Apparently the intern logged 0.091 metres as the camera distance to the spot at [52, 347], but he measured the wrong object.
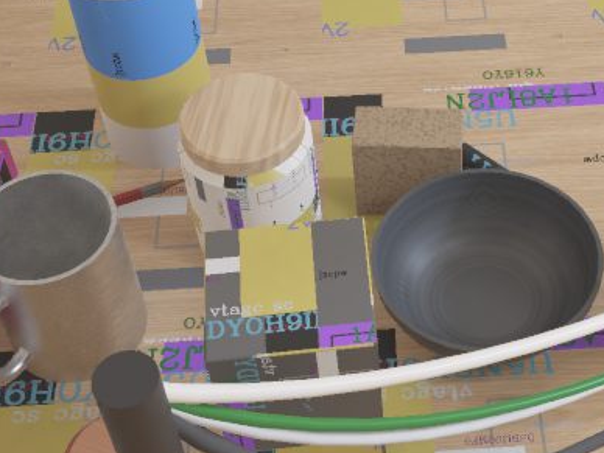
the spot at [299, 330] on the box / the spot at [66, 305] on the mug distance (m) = 0.218
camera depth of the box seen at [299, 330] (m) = 0.555
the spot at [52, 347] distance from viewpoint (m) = 0.759
